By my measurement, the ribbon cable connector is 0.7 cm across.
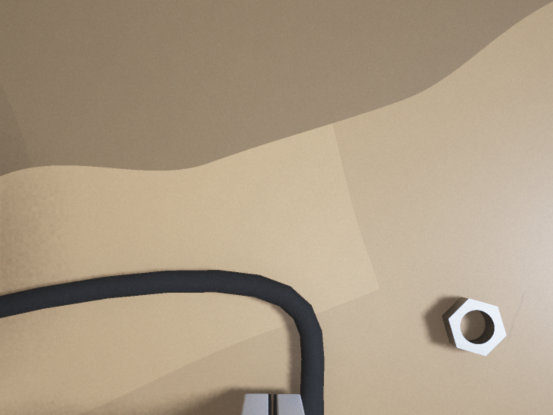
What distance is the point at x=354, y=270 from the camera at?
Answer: 13.5 cm.
